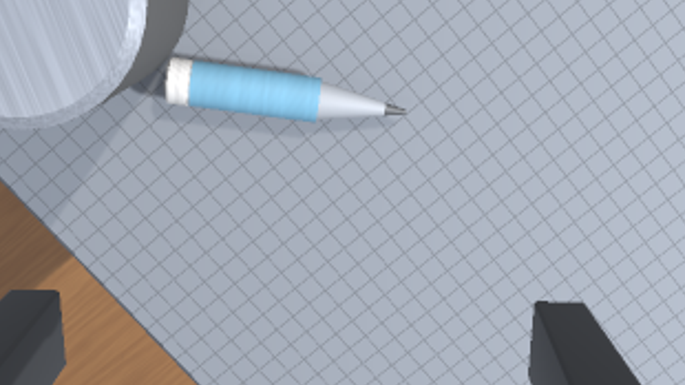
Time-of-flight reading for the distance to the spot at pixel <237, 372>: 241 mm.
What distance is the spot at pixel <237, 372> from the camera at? 241 mm
